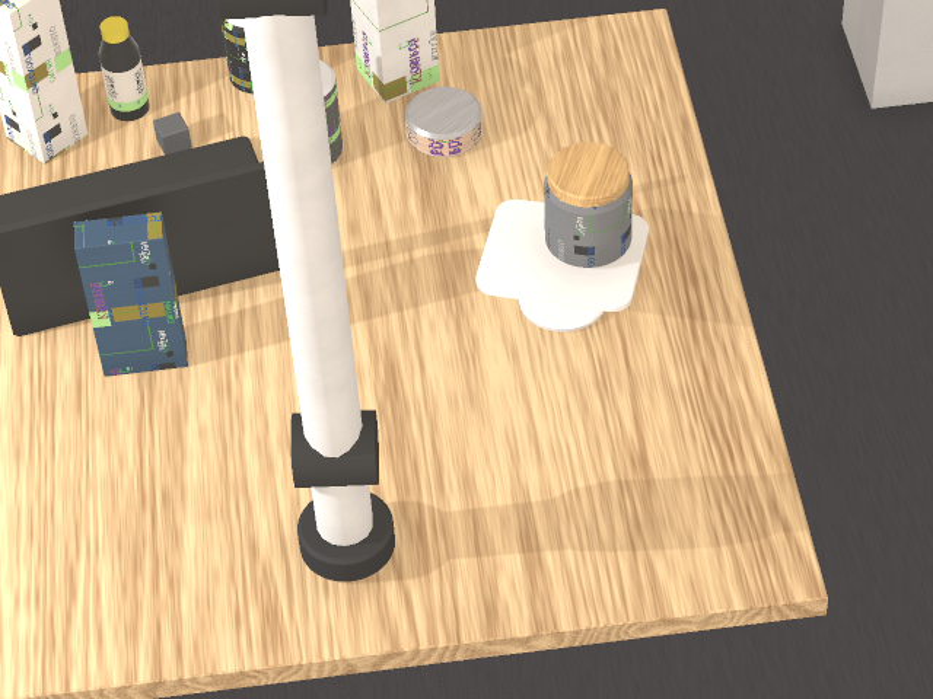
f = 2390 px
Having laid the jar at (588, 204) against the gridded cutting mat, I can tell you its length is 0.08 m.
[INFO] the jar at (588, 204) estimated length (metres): 0.08
